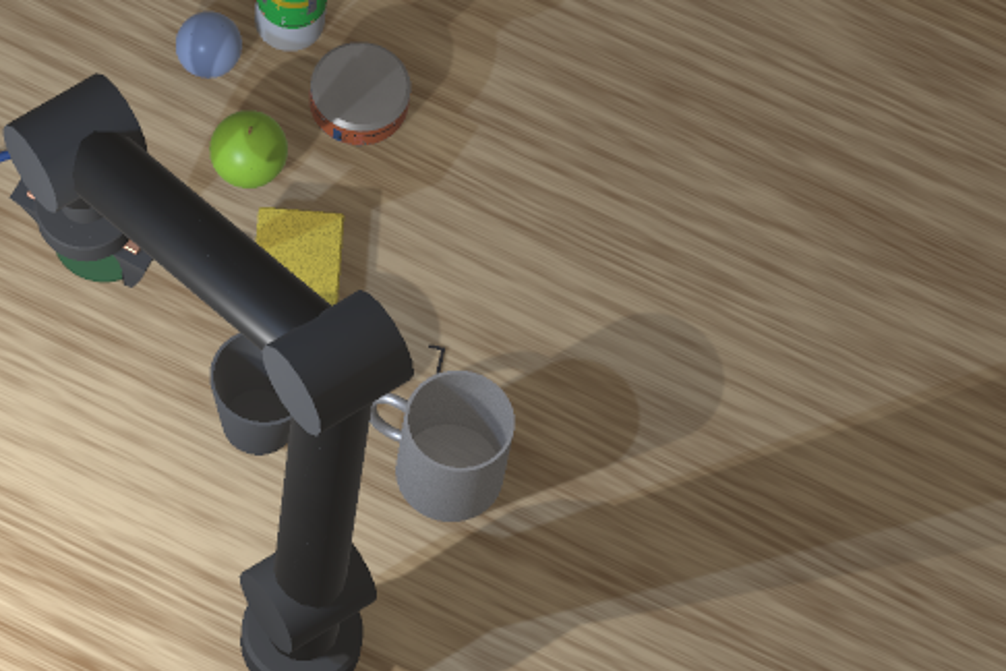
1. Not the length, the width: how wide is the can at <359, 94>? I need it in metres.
About 0.08 m across.
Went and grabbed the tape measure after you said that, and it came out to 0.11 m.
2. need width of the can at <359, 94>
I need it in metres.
According to the information above, 0.11 m.
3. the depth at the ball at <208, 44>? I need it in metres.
That's 5.98 m.
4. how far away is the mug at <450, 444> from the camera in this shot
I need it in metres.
It's 5.86 m away.
